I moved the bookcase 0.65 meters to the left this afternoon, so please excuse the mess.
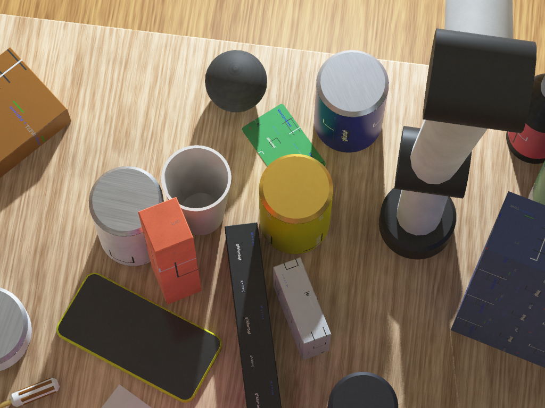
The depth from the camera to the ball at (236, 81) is 1.64 meters.
